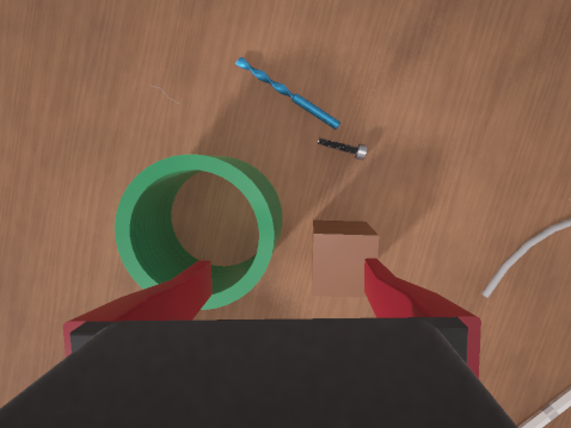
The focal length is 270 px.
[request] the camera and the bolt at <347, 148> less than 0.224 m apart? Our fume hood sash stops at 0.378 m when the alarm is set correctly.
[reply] Yes.
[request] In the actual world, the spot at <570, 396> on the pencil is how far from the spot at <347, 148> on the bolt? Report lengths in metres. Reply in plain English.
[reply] Between the spot at <570, 396> on the pencil and the spot at <347, 148> on the bolt, the distance is 0.262 m.
